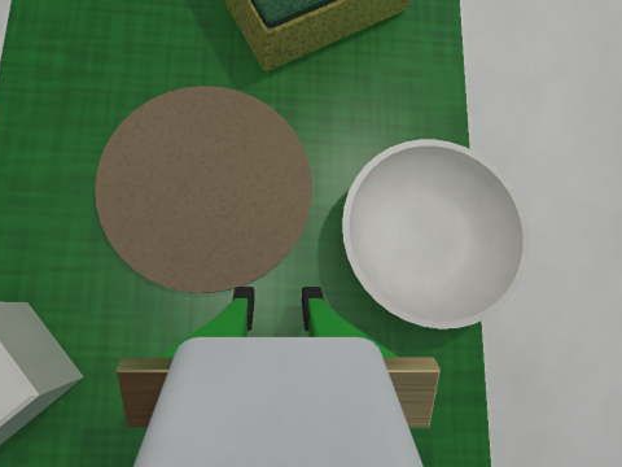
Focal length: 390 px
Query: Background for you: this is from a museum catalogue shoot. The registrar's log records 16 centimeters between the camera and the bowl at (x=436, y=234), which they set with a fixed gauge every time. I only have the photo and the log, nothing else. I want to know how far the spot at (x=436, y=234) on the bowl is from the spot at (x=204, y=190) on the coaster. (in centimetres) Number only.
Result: 9.2
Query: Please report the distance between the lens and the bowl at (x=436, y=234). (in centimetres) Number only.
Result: 16
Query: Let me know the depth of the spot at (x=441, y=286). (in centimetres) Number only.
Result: 15.5
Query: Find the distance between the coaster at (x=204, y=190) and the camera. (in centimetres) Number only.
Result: 14.9
